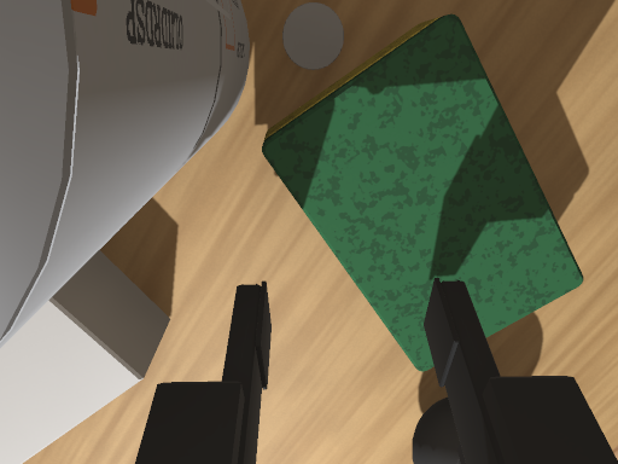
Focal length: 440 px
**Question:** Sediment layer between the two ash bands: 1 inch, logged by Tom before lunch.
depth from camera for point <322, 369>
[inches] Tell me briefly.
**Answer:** Point <322, 369> is at a depth of 6.8 inches.

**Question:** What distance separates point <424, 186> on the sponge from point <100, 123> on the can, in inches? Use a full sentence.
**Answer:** A straight line from point <424, 186> on the sponge to point <100, 123> on the can would be 4.1 inches long.

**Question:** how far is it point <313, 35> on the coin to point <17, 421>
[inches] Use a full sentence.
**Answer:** In the real scene, point <313, 35> on the coin and point <17, 421> are separated by 5.7 inches, point to point.

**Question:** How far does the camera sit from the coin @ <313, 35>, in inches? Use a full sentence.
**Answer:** Relative to the camera, the coin @ <313, 35> sits at a depth of 5 inches.

